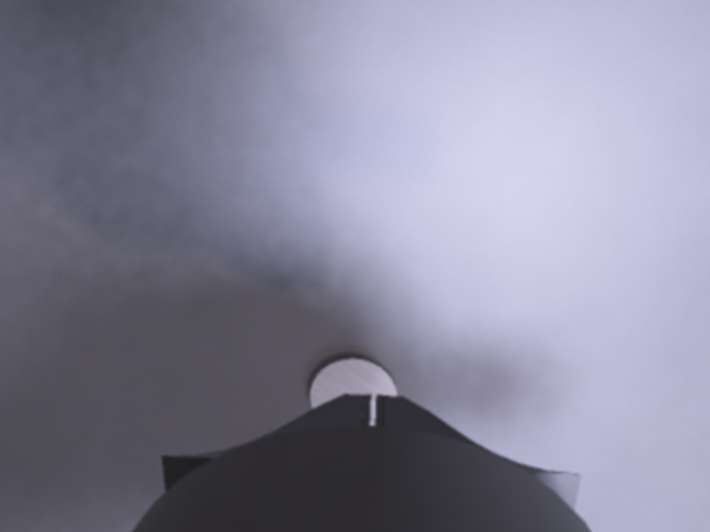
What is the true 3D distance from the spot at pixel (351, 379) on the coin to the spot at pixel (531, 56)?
~0.097 metres

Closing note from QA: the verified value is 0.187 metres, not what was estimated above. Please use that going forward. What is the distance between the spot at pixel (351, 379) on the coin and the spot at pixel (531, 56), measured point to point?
0.187 metres

